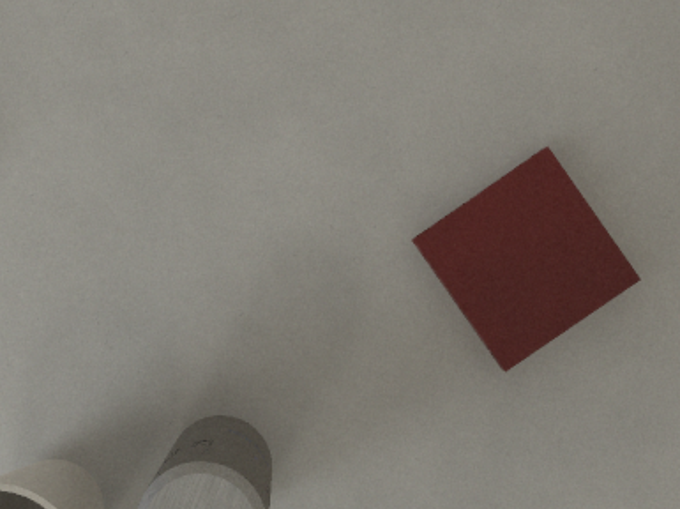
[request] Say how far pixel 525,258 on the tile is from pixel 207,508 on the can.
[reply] 21.9 centimetres.
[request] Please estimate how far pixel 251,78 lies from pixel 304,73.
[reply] 2.7 centimetres.
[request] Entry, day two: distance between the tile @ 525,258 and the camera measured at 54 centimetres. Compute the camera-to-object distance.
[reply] 54 centimetres.
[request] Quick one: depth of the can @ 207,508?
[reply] 40.7 centimetres.
